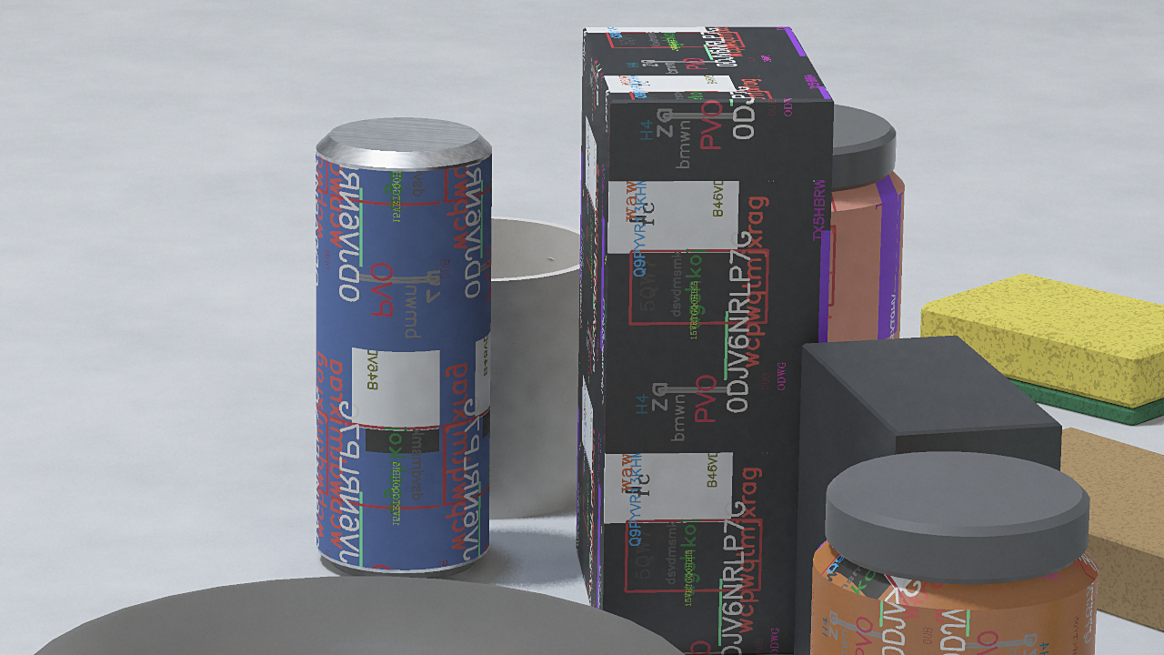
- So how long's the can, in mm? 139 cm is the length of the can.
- It looks closer to 139mm, so I'd double-check that 139 cm.
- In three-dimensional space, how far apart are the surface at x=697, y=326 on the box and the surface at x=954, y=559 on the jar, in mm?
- 201mm.
